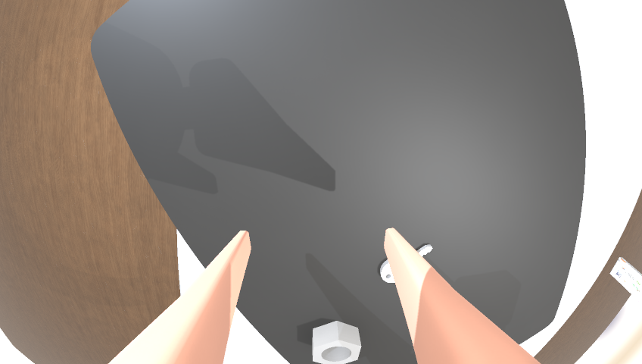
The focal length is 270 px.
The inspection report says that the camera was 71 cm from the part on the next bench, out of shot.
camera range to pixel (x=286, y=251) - 17.2 cm.
